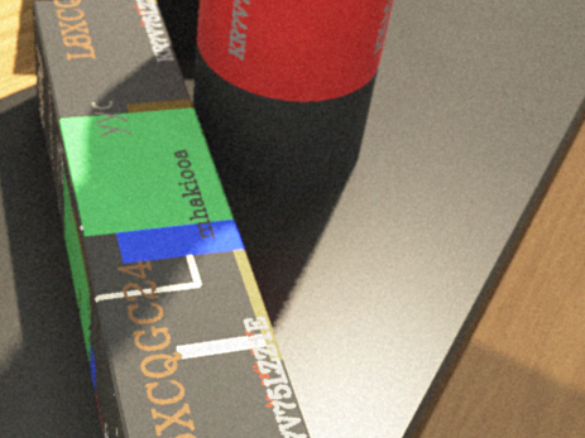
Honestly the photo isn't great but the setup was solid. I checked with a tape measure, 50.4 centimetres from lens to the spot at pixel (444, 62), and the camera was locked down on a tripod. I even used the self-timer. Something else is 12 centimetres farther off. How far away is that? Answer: Going by the figure you gave, it's 62.4 centimetres.
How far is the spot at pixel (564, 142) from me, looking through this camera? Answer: The spot at pixel (564, 142) is at a depth of 47.3 centimetres.
